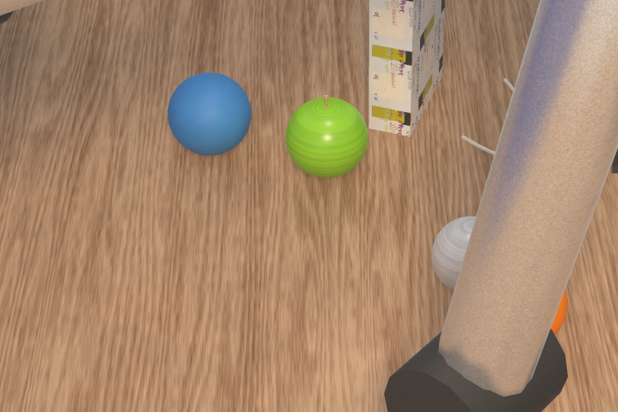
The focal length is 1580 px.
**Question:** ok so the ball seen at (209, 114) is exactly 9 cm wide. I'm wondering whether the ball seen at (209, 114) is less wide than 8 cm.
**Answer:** Nope

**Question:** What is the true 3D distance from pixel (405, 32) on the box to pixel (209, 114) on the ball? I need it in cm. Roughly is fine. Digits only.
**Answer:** 23

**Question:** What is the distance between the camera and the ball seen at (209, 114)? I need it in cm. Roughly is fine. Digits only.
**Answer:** 171

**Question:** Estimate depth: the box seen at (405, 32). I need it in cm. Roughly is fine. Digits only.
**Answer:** 172

